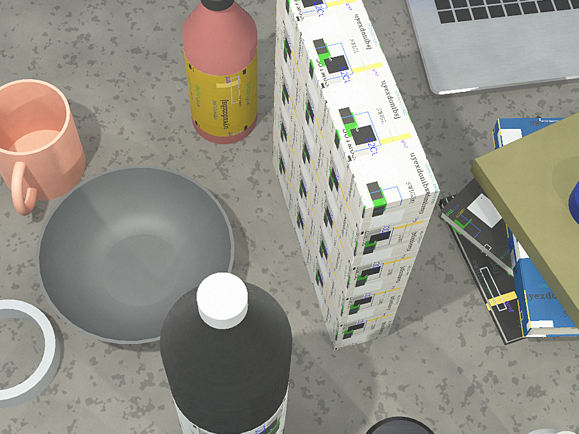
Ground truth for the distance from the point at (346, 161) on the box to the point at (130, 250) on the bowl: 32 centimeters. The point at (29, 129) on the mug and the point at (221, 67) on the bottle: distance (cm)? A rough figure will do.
approximately 22 centimeters
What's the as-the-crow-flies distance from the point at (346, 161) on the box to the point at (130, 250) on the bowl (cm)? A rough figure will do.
32 centimeters
